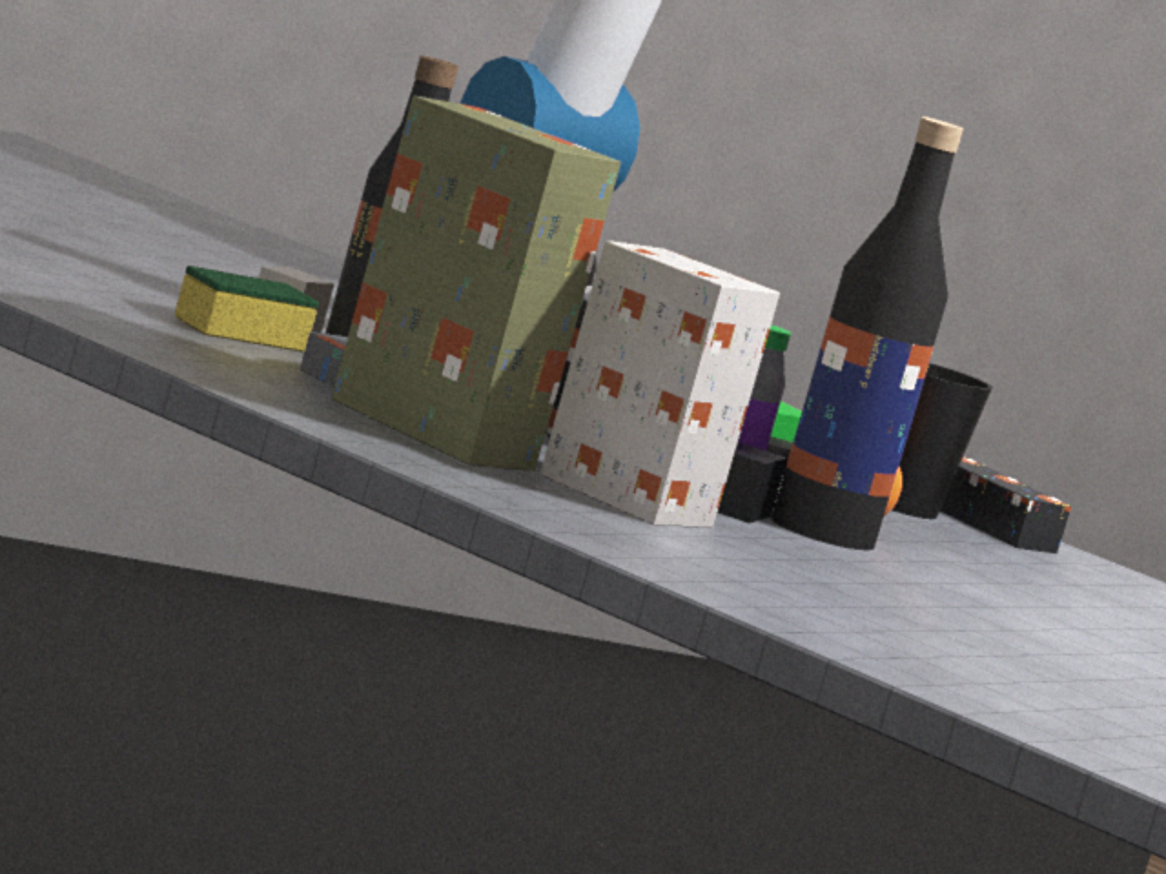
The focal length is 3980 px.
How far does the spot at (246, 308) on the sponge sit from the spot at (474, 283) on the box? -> 0.28 m
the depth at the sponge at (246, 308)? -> 2.92 m
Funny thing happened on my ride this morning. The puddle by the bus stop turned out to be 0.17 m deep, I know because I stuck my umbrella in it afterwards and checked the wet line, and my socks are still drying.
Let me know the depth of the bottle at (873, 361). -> 2.75 m
